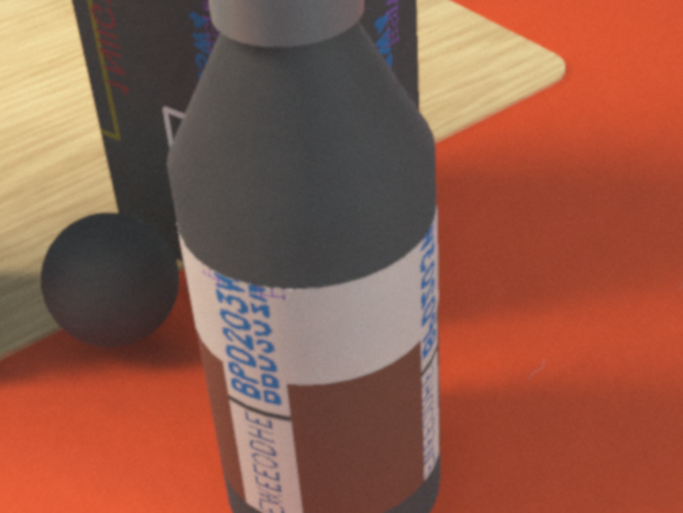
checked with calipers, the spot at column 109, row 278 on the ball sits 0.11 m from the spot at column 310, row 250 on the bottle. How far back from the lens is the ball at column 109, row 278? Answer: 0.324 m
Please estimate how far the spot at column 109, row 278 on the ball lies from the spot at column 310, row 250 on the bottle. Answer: 0.11 m
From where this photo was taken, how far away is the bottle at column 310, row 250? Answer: 0.229 m
